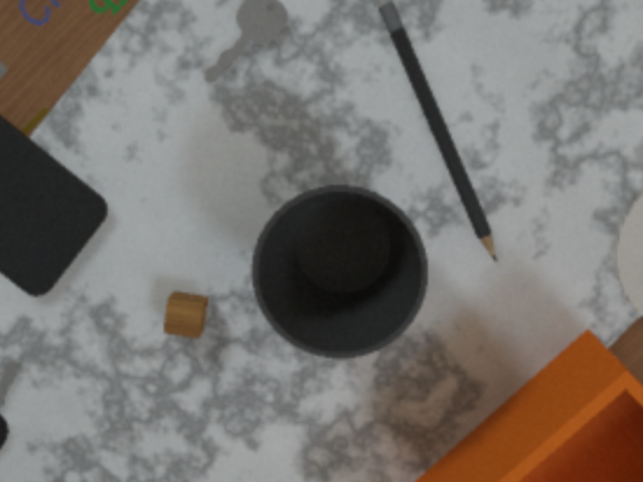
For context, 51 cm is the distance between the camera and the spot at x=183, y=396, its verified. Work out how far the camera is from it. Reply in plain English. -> According to the information above, 51 cm.
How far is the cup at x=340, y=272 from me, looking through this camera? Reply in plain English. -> That's 49.2 cm.
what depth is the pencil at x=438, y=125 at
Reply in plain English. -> It's 47.5 cm away.
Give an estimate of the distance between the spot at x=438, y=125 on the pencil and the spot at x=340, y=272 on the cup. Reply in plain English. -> It comes to 8.8 cm.
